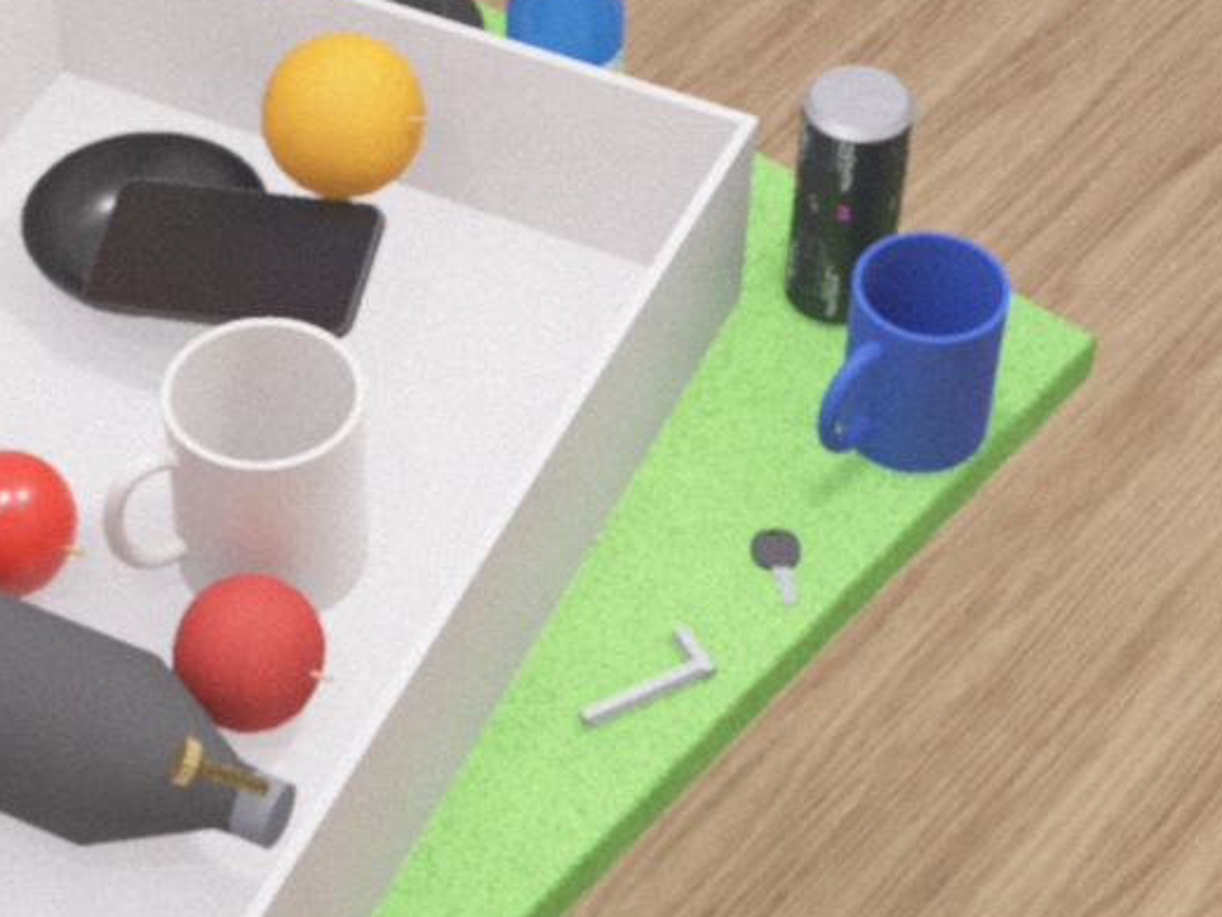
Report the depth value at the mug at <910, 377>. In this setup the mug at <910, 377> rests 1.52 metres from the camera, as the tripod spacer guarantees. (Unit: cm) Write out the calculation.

Depth = 152.0 cm (your figure)
Answer: 152.0 cm
